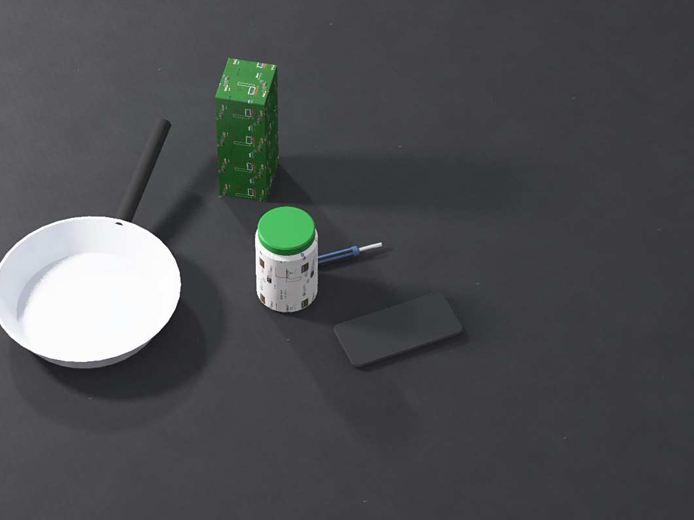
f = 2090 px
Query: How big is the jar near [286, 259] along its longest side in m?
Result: ~0.14 metres
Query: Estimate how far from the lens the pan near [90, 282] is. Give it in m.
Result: ~2.71 metres
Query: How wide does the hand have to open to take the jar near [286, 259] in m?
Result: ~0.08 metres
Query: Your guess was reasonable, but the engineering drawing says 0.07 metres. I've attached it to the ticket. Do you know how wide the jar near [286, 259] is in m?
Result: 0.07 metres
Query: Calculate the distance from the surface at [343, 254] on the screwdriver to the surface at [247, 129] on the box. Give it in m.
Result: ~0.19 metres
